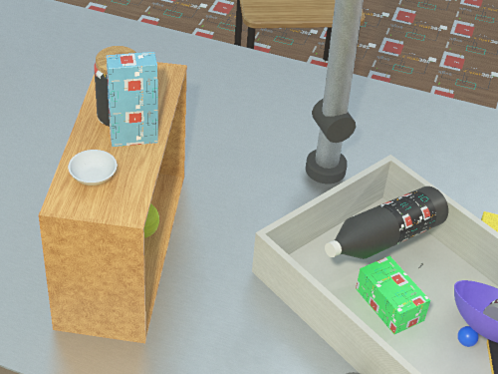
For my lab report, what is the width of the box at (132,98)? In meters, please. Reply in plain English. 0.09 metres or so.
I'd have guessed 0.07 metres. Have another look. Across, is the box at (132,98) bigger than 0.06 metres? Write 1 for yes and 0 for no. 1
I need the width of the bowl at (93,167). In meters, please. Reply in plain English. Somewhere near 0.09 metres.
